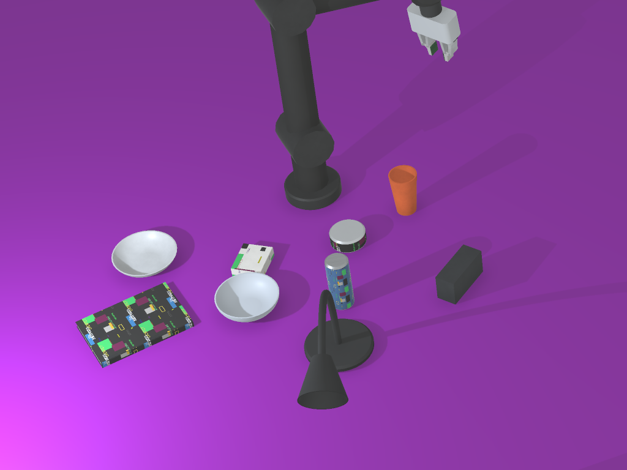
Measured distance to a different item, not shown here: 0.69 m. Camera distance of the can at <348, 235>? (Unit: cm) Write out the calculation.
True size: about 8.4 cm
Edges: (330, 238), (366, 233)
Size in the image = sqrt((366 - 330)^2 + (238 - 233)^2) = 36 px
Focal length: about 1750 px
Depth = focal length * true size / size in the image = 1750 * 8.4 / 36 = 408.3 cm
